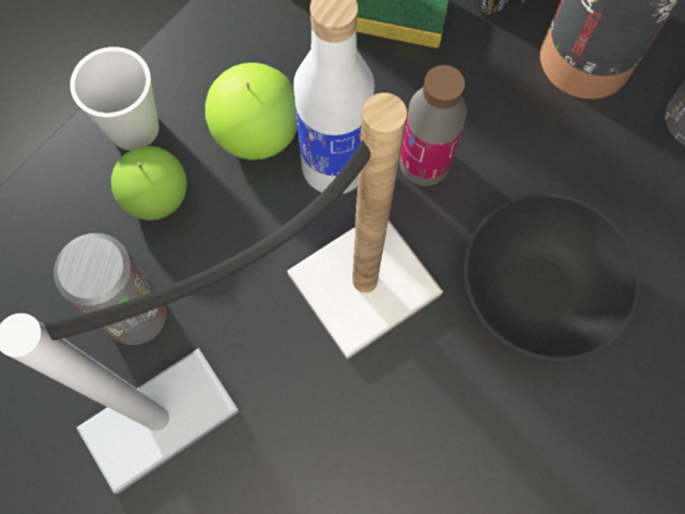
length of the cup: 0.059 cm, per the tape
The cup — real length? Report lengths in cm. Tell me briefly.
I think there's been a mix-up: it looks like 8.7 cm, not 0.059 cm.

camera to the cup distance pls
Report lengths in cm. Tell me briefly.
Its depth is about 71.2 cm.

